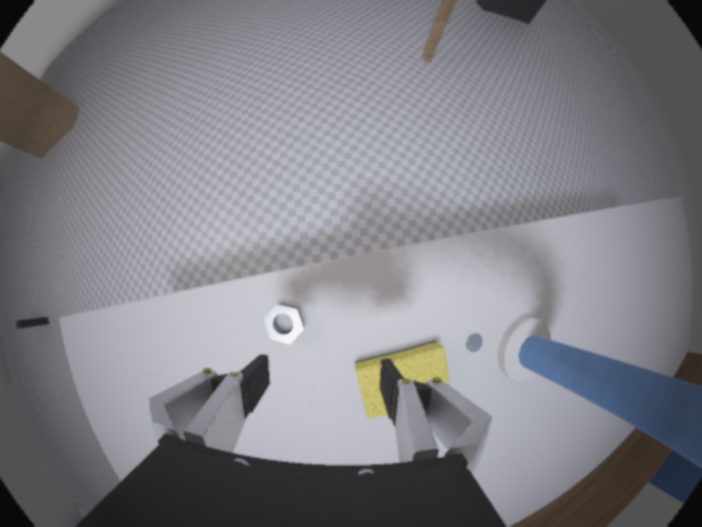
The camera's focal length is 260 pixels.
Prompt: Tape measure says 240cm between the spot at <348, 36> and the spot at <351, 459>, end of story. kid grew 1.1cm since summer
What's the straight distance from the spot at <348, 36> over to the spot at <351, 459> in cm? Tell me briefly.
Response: 240cm, as you mentioned.

